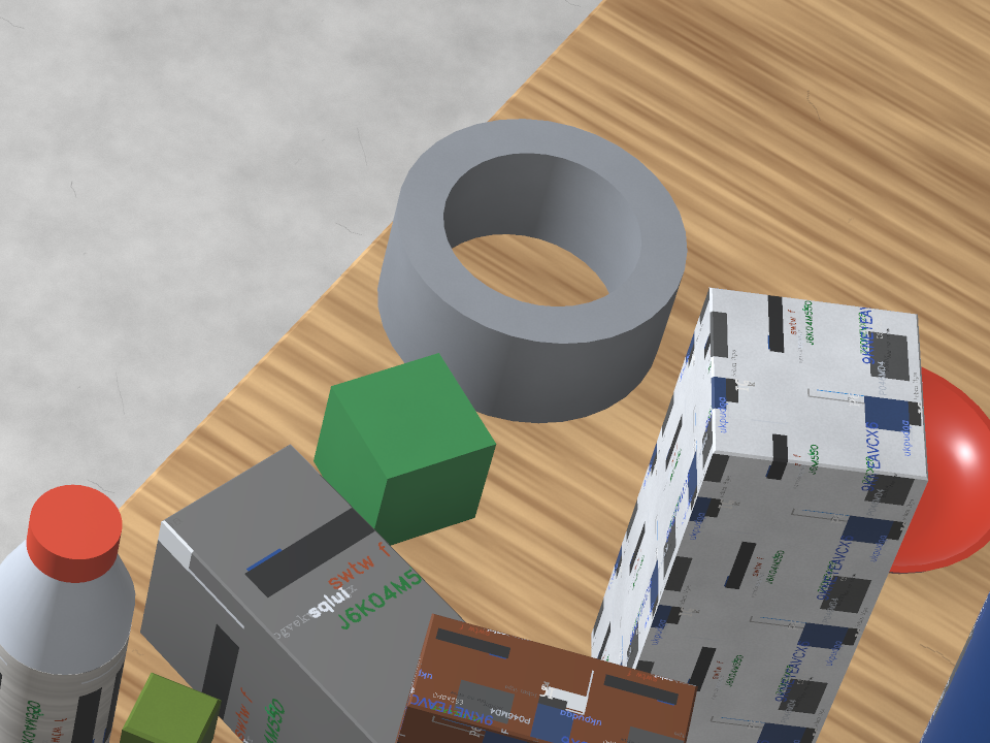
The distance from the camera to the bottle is 1.33 m.
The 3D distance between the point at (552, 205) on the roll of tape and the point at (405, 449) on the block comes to 0.16 m.
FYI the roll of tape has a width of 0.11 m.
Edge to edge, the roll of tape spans 0.11 m.
